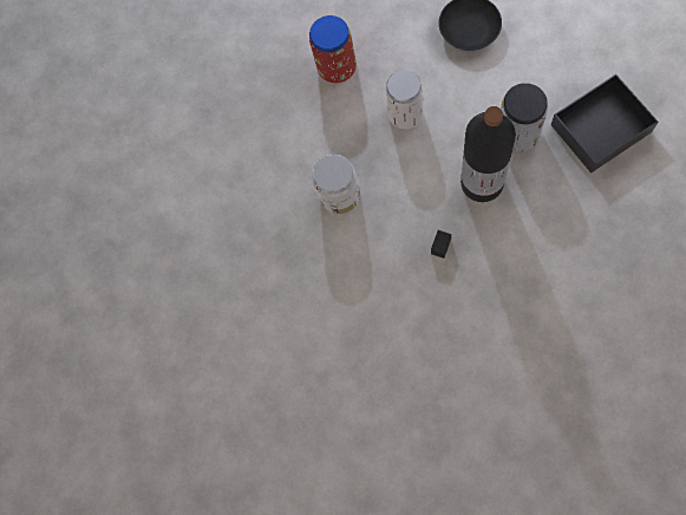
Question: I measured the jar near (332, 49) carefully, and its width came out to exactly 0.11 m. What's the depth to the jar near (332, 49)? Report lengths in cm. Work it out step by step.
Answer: True size ≈ 11.0 cm (your figure)
Opposite edges: (312, 52), (352, 45)
Size in pixels = sqrt((352 - 312)^2 + (52 - 45)^2) = 41 px
Focal length ≈ 770 px
Distance = focal length * true size / size in pixels = 770 * 11.0 / 41 = 206.6 cm
